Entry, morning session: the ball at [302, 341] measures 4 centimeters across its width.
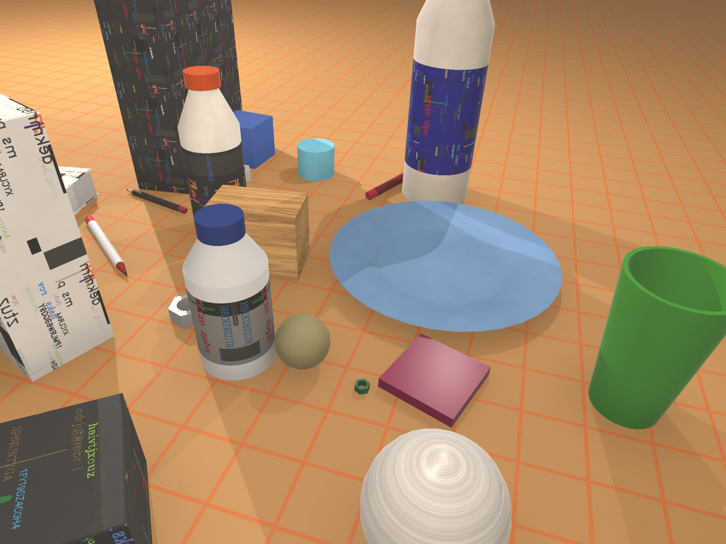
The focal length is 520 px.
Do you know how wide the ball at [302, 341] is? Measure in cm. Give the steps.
Physical span ~ 4.0 cm (given)
So the width is 4.0 cm.
